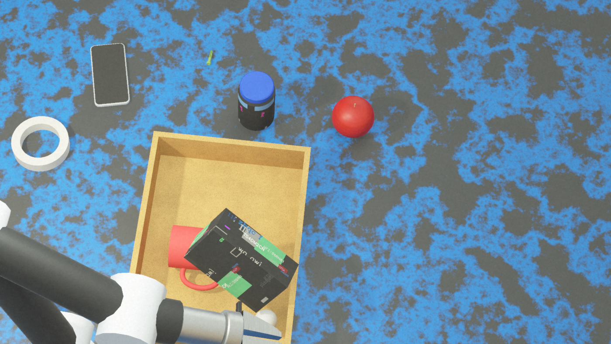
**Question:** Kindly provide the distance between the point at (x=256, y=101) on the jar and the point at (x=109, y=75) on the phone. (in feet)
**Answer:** about 1.1 ft

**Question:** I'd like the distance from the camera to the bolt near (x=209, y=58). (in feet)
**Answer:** about 8.5 ft

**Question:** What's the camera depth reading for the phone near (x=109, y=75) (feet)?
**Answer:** about 8.4 ft

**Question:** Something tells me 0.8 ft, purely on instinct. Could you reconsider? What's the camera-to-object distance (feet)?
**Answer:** about 8.4 ft

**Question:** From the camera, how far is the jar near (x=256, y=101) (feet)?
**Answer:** about 7.9 ft

